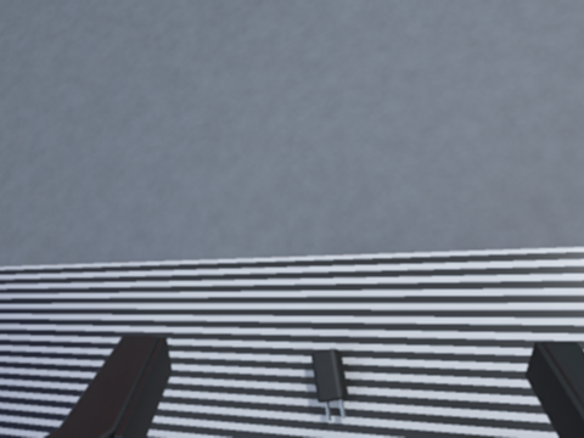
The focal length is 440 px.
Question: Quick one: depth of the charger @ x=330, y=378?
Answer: 373 millimetres

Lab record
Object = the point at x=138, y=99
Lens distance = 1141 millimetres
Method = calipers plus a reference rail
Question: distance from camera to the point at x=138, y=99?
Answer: 1141 millimetres

